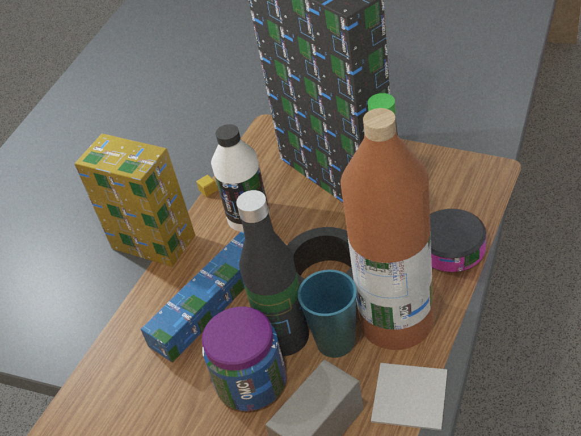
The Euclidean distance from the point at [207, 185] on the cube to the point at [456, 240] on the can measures 369 mm.
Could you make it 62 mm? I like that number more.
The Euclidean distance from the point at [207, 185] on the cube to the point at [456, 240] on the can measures 369 mm.
